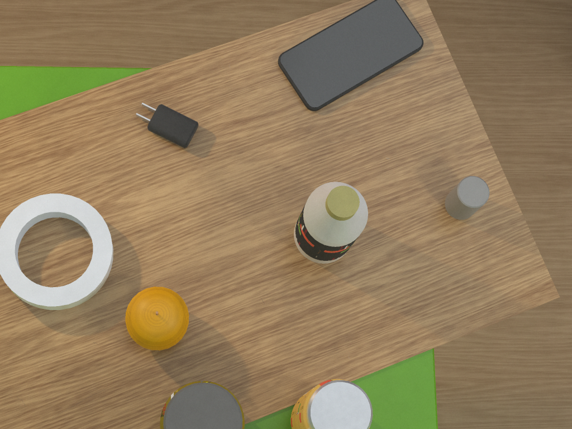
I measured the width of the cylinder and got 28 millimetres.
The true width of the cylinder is 28 millimetres.
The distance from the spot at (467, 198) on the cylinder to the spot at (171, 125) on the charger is 273 millimetres.
